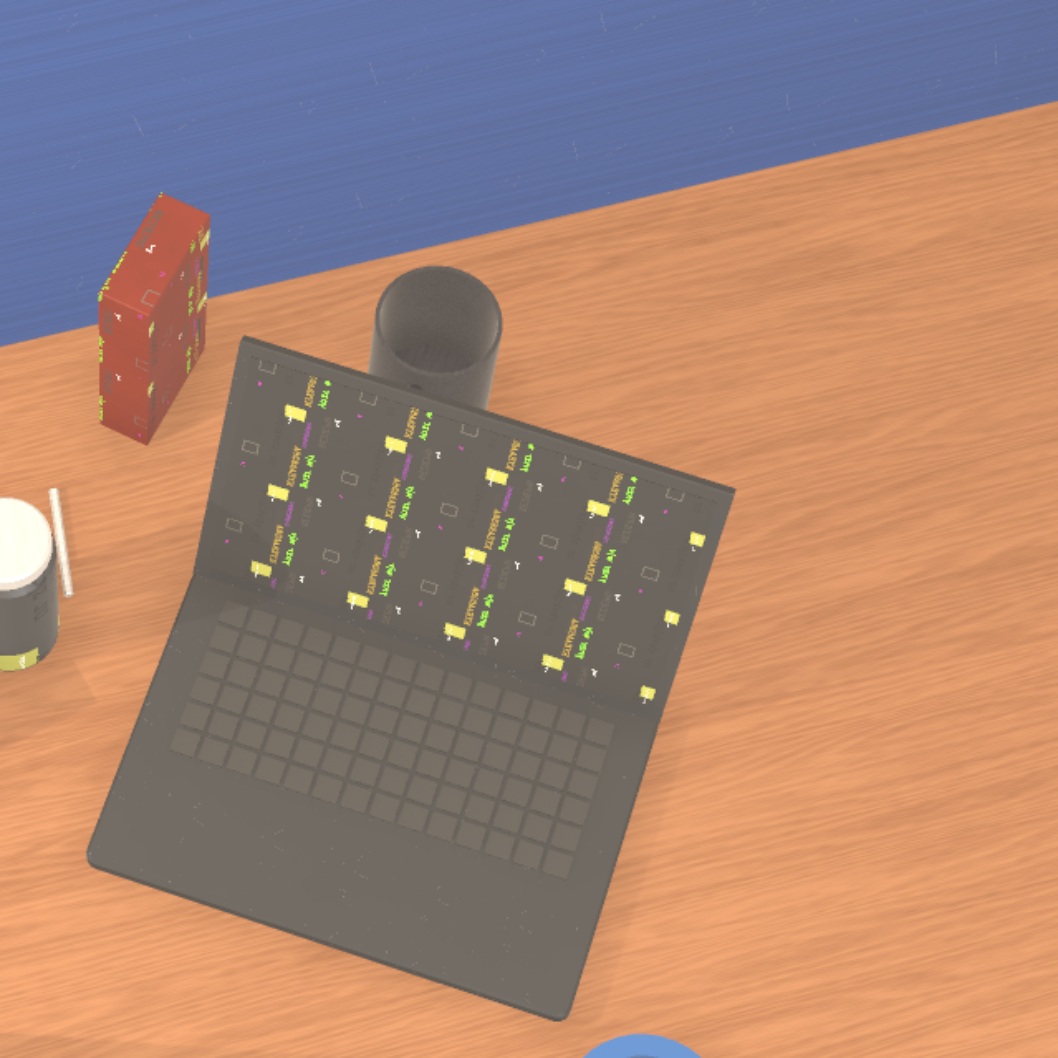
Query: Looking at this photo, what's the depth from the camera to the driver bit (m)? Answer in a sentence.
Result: Seen from the camera, the driver bit lies at a depth of 2.29 meters.
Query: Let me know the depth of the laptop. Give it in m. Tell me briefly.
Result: The scene depth at the laptop is 2.25 meters.
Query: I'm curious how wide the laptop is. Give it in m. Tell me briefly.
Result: Edge to edge, the laptop spans 0.32 meters.
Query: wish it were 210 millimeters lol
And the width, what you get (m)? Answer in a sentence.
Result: The span of the laptop from edge to edge is 0.32 meters.
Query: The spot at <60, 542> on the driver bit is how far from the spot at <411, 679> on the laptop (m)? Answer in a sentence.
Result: A string stretched from the spot at <411, 679> on the laptop to the spot at <60, 542> on the driver bit would measure 0.25 meters.
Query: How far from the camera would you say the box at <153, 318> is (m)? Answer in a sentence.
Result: Along the camera's viewing axis, the box at <153, 318> is 2.19 meters out.
